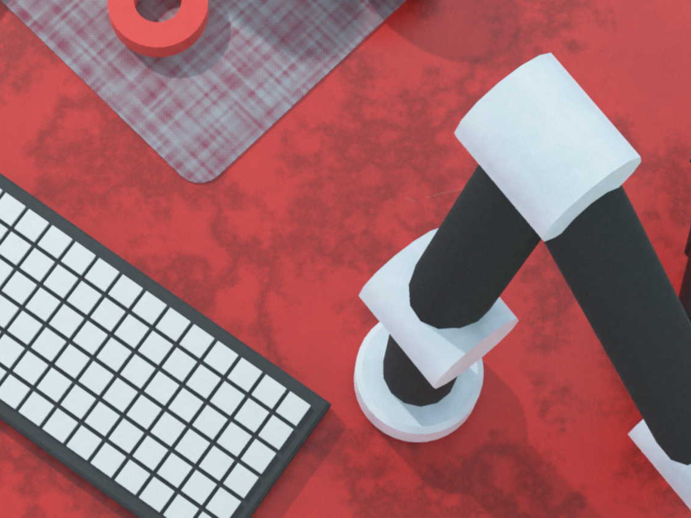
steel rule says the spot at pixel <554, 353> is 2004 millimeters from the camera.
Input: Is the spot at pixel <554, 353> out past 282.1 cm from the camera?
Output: No.
